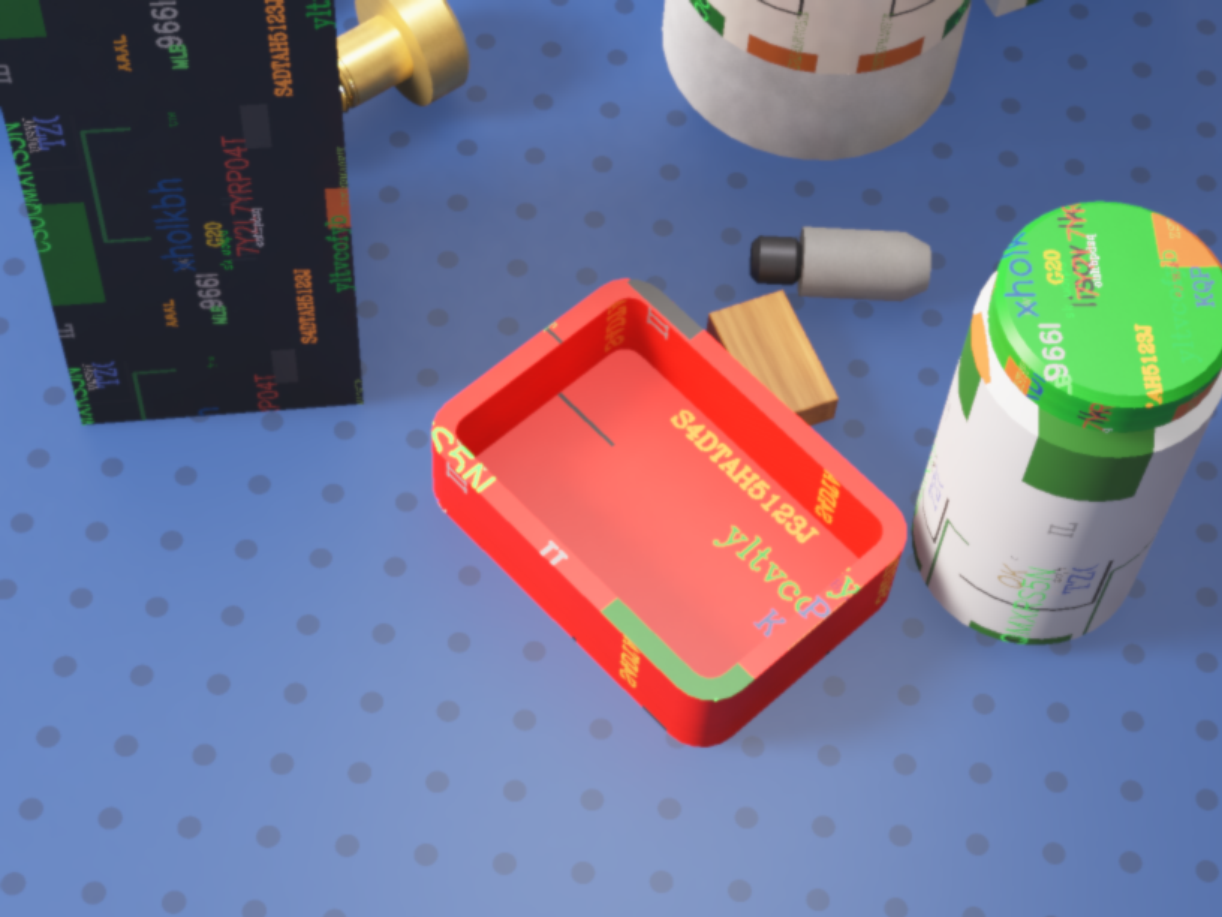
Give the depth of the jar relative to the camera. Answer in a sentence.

That's 0.597 m.

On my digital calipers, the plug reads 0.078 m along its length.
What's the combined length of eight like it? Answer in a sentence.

That comes to 0.624 m.

